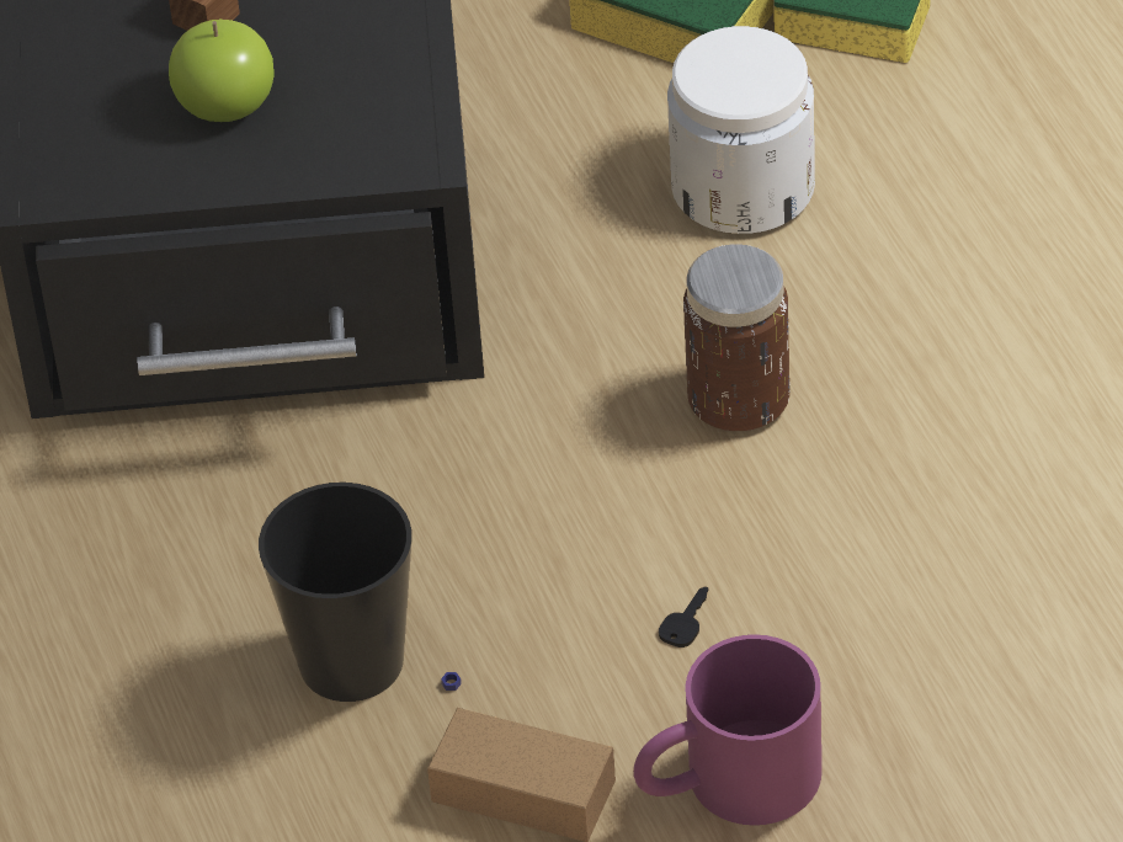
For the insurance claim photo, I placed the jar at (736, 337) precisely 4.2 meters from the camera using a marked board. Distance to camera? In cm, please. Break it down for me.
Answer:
Depth ~ 420.0 cm (as stated)
No estimate is needed, so the answer is 420.0 cm.
